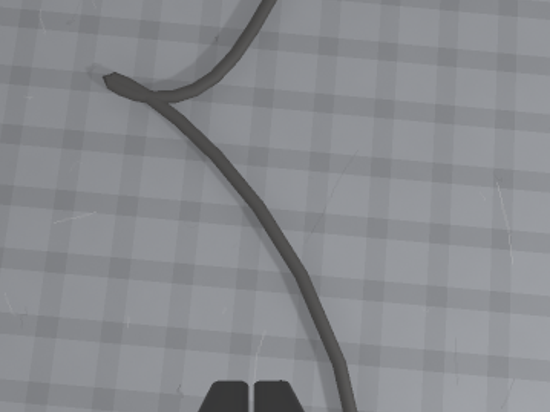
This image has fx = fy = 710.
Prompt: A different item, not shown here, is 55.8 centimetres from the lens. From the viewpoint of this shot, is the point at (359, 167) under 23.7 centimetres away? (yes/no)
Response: no

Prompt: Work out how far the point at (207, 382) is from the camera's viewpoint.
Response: roughly 30.9 centimetres

